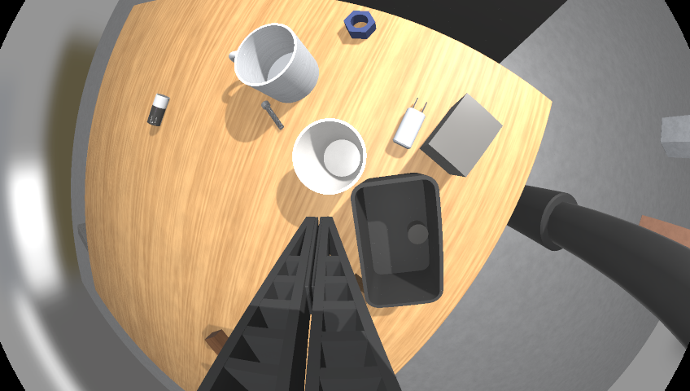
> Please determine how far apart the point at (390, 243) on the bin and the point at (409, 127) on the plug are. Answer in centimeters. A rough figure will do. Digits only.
15
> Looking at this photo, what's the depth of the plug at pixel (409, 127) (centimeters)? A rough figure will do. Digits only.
26
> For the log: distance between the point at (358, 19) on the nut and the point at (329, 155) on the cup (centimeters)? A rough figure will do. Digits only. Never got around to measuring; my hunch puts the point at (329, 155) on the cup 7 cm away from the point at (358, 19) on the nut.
21
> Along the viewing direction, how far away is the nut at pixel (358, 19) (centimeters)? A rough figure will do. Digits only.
27
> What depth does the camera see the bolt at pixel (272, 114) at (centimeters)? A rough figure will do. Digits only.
31
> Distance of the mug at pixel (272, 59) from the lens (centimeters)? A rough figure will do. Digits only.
29
